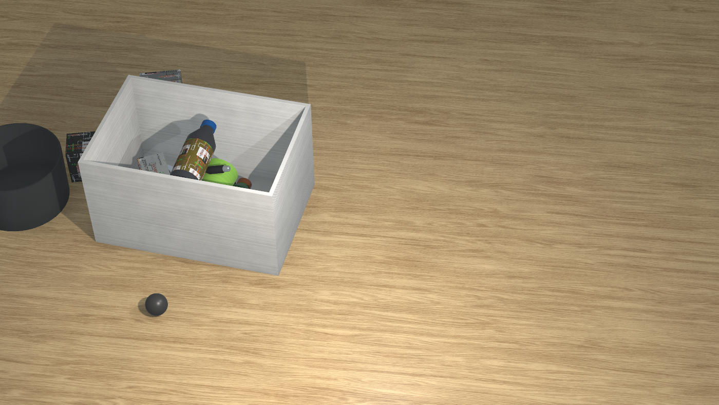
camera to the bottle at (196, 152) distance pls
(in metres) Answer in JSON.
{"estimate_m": 2.53}
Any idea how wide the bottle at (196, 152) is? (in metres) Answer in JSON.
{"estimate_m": 0.06}
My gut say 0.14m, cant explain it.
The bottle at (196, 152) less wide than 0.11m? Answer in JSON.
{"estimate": true}
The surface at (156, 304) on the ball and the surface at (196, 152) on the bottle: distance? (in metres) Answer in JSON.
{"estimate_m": 0.3}
